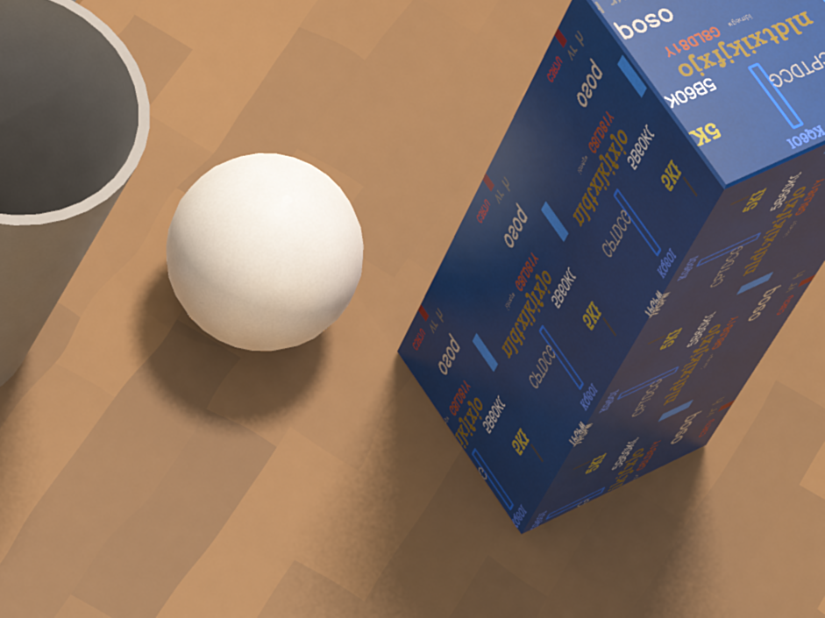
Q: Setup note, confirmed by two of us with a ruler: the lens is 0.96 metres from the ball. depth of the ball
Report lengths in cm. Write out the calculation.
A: Distance = 96.0 cm (your figure)
There's nothing to calculate: the depth is 96.0 cm.
